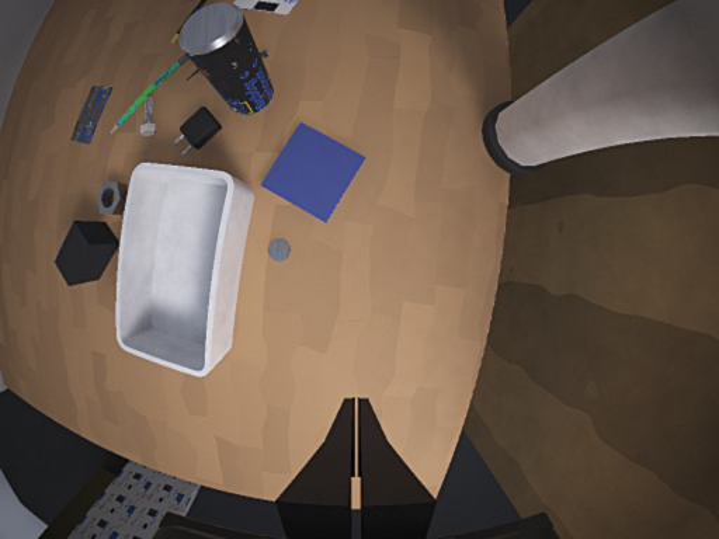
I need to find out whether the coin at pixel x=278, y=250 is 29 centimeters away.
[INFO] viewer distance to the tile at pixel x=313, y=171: 28.7 centimeters
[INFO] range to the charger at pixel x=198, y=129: 26.2 centimeters
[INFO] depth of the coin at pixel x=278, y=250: 29.8 centimeters
